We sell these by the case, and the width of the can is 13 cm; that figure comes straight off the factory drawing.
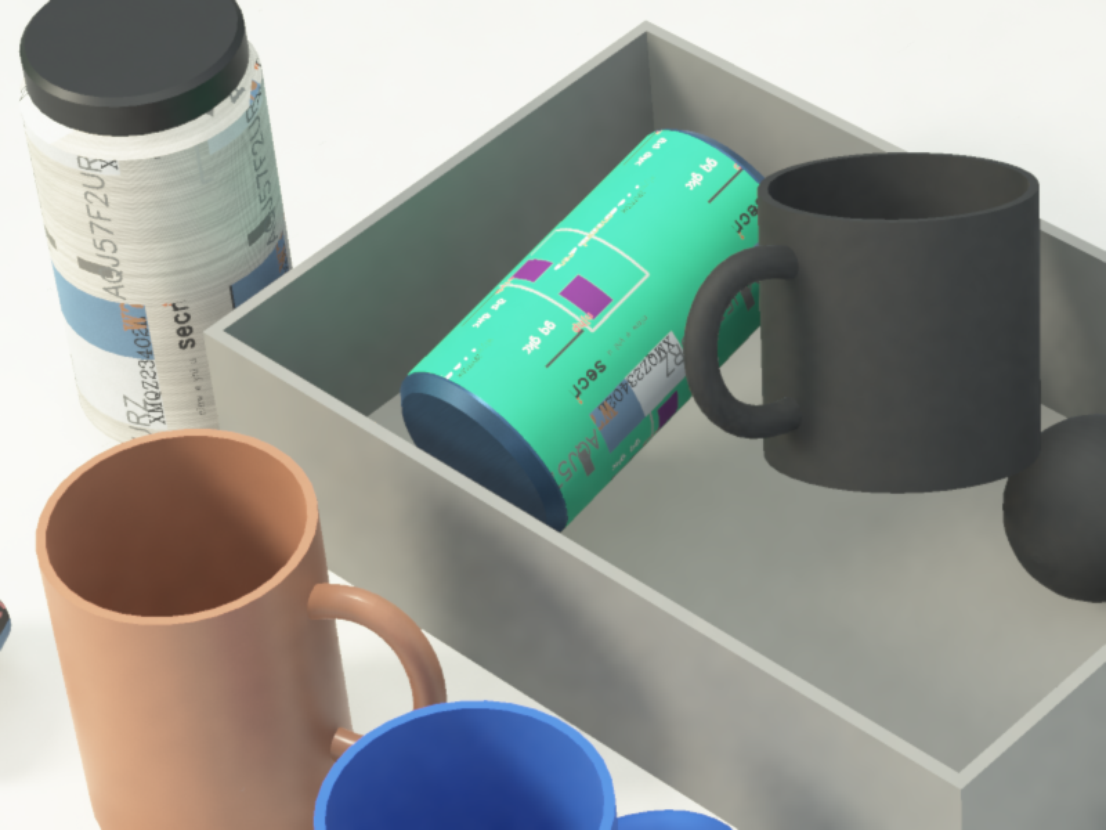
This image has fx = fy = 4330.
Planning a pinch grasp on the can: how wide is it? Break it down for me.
Real span: about 13.0 cm (given)
There's nothing to calculate: the width is 13.0 cm.
